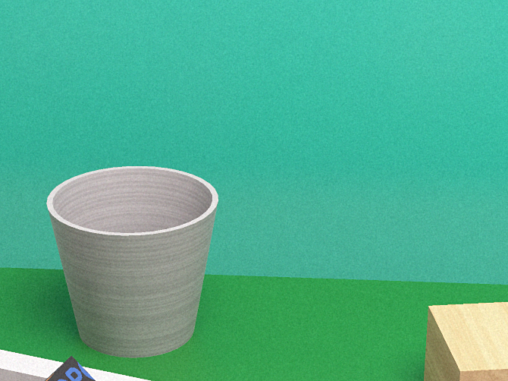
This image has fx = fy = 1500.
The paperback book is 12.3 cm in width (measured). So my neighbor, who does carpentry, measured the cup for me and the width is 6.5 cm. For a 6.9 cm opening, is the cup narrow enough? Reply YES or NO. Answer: YES
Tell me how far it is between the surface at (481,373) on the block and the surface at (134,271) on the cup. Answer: 15 cm
